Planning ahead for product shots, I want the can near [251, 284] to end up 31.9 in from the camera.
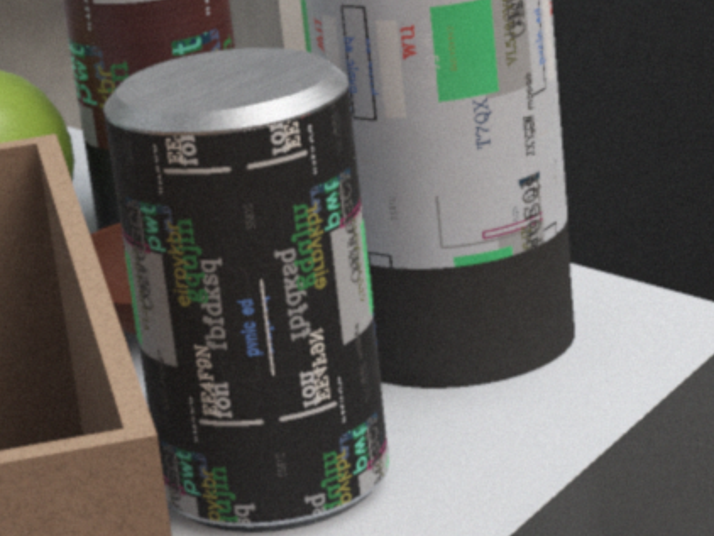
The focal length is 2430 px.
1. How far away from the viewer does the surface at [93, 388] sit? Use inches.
Along the camera's viewing axis, the surface at [93, 388] is 21.4 in out.
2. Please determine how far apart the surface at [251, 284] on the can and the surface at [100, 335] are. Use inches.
Measured point to point, the surface at [251, 284] on the can and the surface at [100, 335] are 5.8 in apart.
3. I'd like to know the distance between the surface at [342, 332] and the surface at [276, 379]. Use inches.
A straight line from the surface at [342, 332] to the surface at [276, 379] would be 0.9 in long.
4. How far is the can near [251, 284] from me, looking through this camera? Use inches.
The can near [251, 284] sits 25.2 in from the camera.
